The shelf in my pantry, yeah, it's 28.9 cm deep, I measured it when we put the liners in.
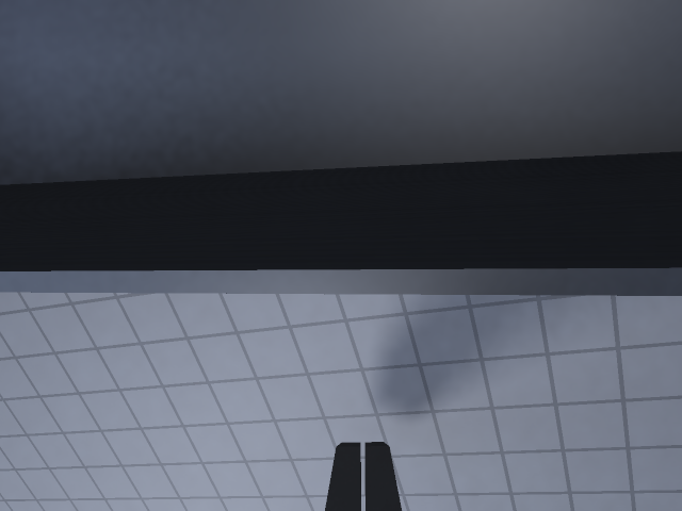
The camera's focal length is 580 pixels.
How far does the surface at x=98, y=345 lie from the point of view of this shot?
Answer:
13.1 cm
